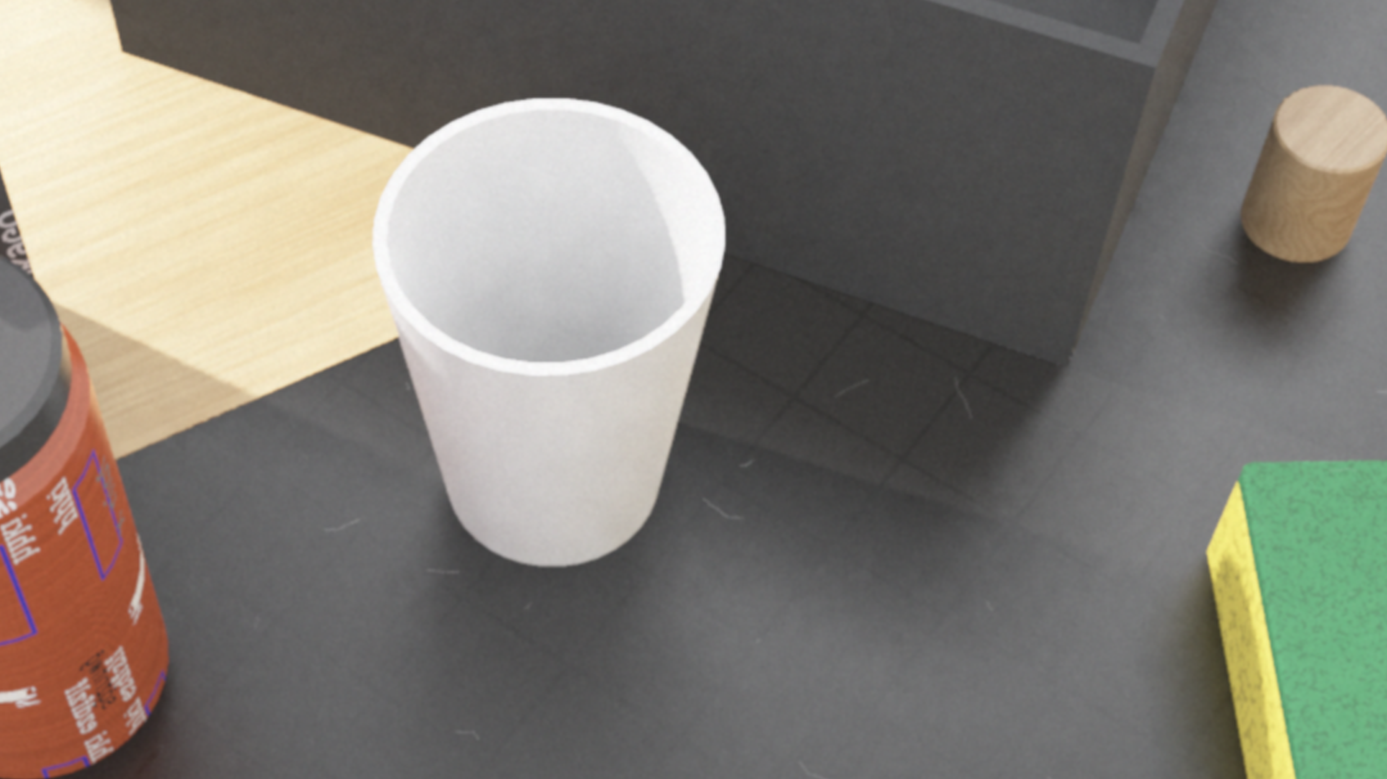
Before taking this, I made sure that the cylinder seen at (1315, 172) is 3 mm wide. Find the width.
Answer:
It looks closer to 3cm, so I'd double-check that 3 mm.
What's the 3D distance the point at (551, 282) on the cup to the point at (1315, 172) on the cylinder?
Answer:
Approx. 21cm.
